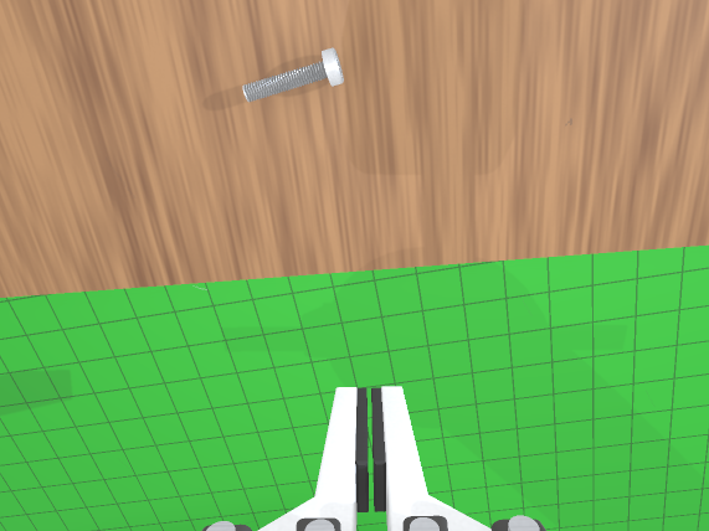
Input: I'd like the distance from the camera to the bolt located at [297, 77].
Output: Looks like 142 mm.
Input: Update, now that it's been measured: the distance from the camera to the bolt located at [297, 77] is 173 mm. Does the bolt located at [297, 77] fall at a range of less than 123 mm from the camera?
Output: No.
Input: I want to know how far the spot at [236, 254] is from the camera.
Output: 209 mm from the camera.
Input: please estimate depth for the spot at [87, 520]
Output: 277 mm.
